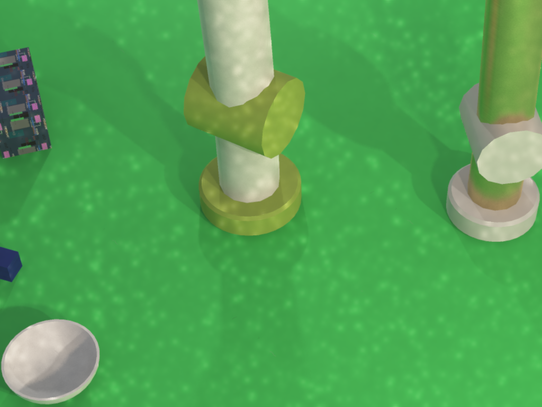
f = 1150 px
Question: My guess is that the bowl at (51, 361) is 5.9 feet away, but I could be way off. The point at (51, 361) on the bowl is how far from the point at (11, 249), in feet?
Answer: ~0.5 feet

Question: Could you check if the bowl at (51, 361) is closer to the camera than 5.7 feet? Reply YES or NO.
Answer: YES.

